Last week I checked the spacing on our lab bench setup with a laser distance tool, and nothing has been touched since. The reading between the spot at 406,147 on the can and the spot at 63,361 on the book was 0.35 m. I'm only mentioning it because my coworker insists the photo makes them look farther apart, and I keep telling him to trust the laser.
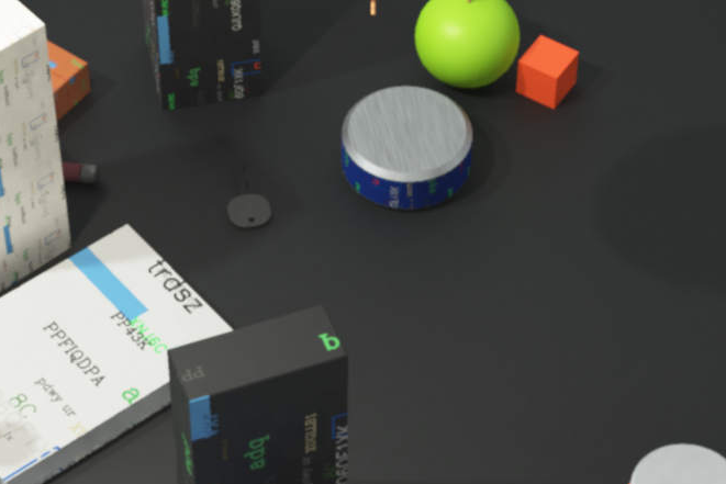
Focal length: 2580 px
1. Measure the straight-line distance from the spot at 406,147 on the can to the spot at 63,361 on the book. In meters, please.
0.35 m.
